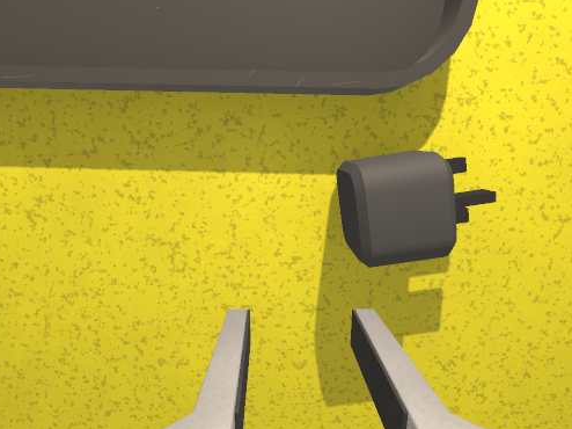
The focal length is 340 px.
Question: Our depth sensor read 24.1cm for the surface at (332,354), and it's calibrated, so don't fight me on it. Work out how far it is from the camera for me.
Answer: 24.1cm

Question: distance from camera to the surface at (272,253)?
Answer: 22.4cm

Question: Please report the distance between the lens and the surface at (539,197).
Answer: 22.3cm

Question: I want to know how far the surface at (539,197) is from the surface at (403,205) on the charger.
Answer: 12.2cm

